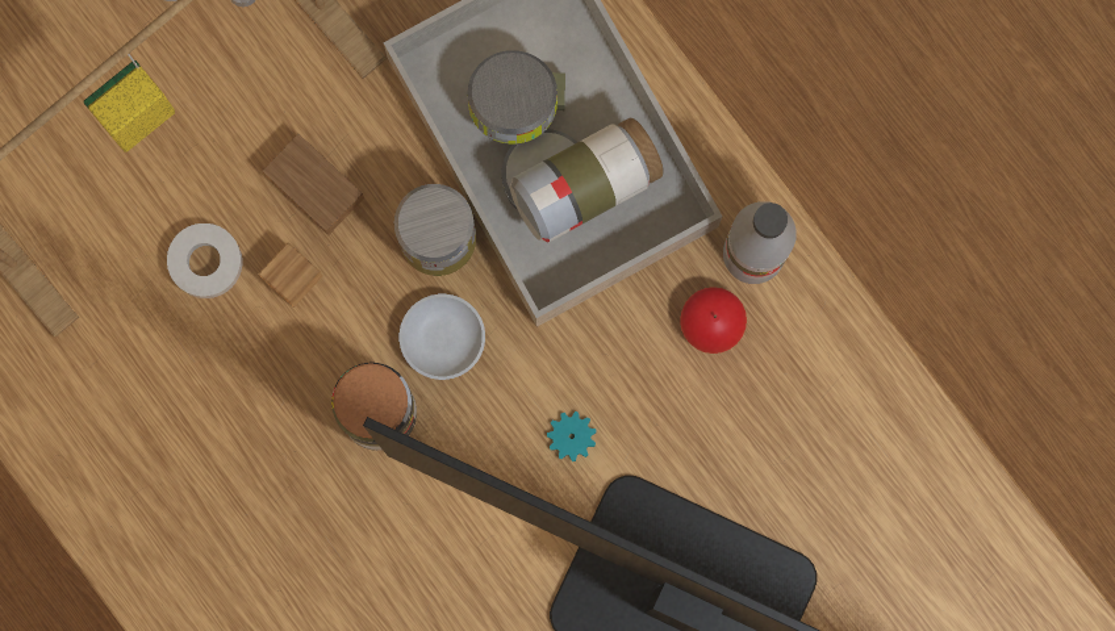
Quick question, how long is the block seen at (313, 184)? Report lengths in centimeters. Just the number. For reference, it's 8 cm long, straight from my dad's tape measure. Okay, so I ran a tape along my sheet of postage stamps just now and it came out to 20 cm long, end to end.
8
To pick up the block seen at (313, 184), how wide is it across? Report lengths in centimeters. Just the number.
5
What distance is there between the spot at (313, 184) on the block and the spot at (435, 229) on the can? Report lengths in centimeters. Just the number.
14
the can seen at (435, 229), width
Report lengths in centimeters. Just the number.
7
